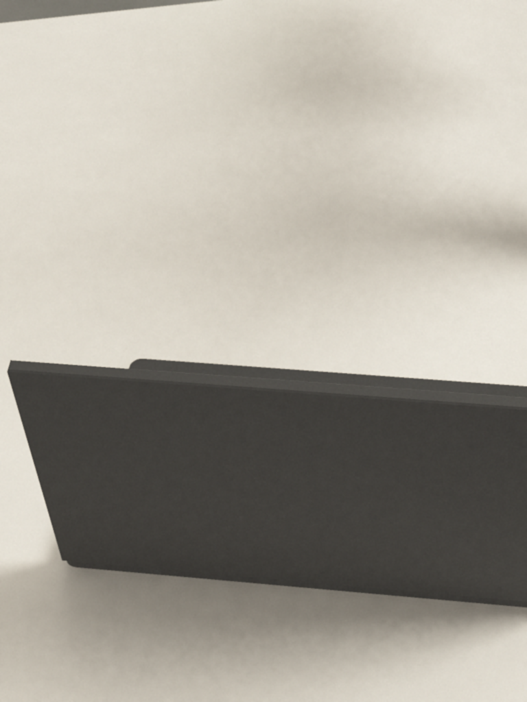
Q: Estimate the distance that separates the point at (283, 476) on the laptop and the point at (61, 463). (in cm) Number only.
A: 12.7
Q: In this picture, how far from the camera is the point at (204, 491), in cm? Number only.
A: 86.9
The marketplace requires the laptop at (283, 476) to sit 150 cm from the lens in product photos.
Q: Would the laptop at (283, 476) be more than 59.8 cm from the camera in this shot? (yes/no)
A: Yes.
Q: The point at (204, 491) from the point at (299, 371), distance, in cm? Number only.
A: 24.8
